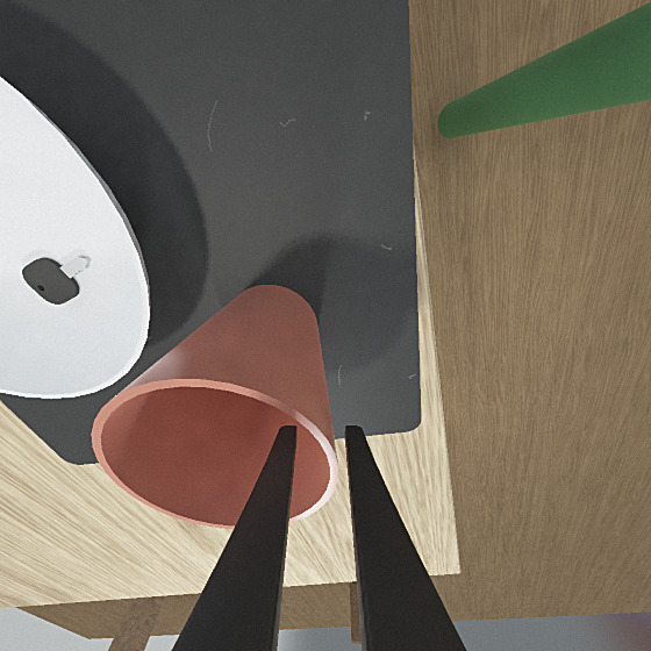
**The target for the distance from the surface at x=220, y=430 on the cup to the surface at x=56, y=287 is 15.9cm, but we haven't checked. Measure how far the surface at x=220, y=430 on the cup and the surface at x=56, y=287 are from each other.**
approx. 13.7cm

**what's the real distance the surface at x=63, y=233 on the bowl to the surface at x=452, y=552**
approx. 50.3cm

